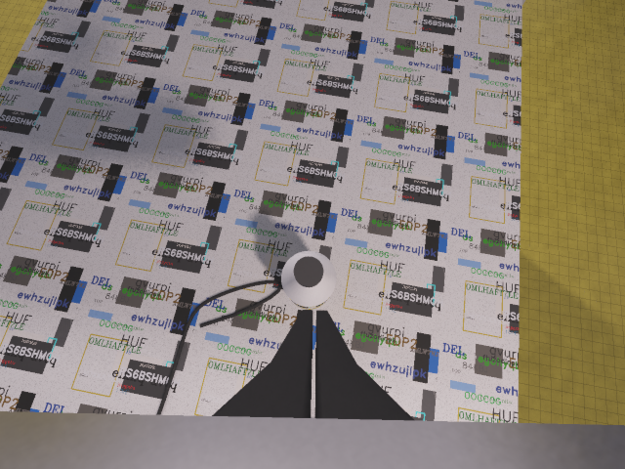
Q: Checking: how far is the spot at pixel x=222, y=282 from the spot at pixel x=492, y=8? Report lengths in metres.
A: 0.737
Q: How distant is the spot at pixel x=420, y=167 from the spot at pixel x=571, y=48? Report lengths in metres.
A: 1.673
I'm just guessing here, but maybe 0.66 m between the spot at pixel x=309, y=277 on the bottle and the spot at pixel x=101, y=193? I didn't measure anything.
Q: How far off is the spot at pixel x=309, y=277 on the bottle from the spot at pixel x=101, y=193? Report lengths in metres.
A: 0.415
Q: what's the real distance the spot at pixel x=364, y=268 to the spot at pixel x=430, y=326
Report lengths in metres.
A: 0.127
